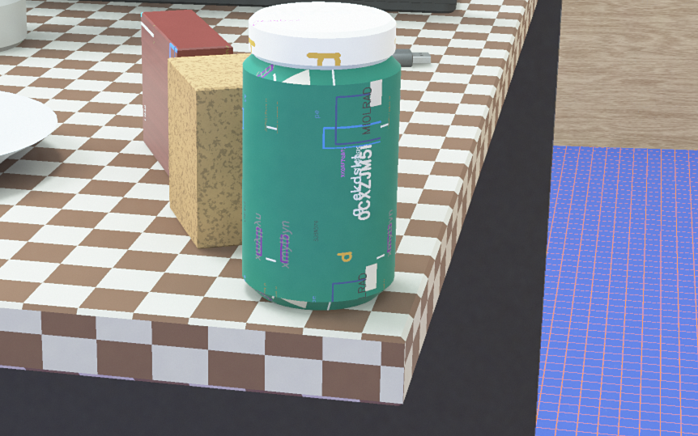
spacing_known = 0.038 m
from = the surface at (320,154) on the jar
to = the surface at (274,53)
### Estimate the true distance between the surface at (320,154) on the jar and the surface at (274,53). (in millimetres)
38 mm

